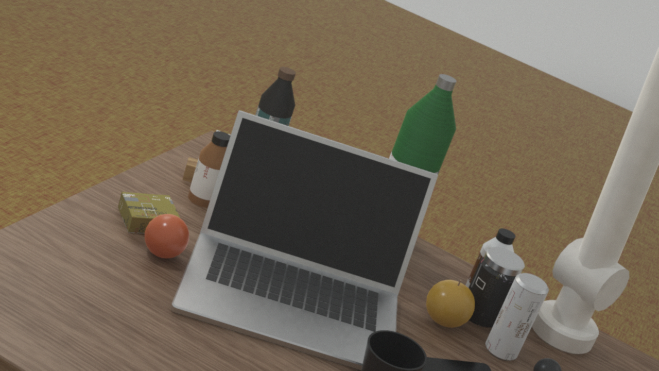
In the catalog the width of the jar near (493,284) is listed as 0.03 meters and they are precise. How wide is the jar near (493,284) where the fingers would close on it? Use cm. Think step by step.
Actual size = 3.0 cm, as given
There's nothing to calculate: the width is 3.0 cm.
